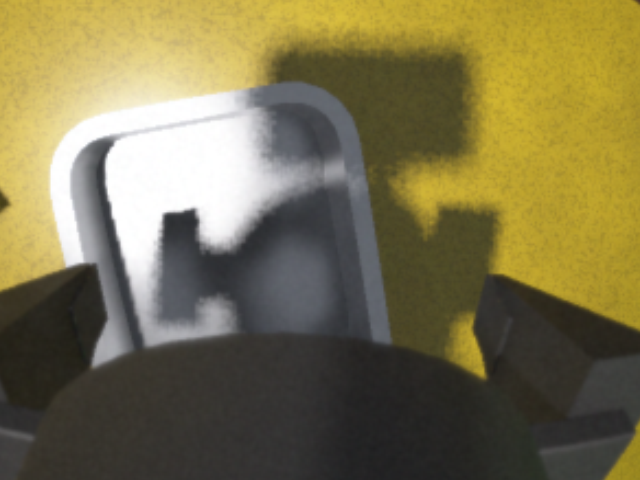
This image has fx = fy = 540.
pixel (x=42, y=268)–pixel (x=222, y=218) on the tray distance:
8 cm
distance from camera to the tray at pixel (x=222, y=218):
22 cm
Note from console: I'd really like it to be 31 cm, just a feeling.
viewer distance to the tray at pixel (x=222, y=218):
22 cm
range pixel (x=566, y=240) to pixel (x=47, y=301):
24 cm
